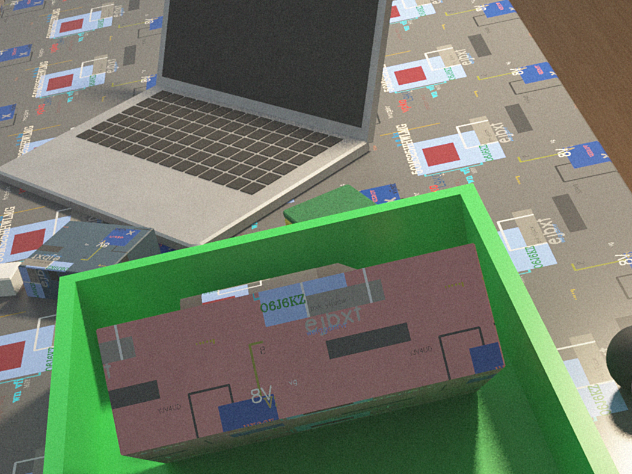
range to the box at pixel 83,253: 1102 mm.
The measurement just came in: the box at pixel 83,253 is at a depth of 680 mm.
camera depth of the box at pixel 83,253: 680 mm.
